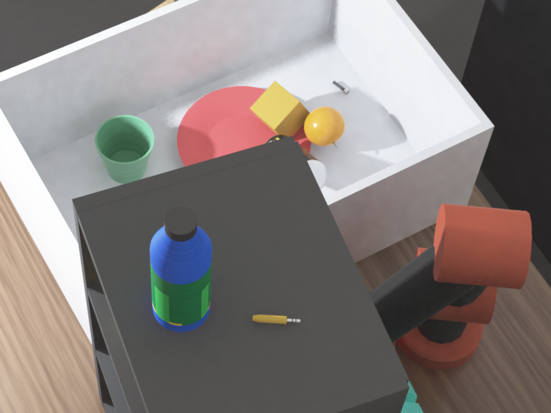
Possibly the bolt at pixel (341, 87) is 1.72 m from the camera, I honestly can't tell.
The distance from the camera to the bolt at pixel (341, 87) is 2.15 m.
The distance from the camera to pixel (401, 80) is 2.04 m.
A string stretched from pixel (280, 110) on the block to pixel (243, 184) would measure 0.61 m.
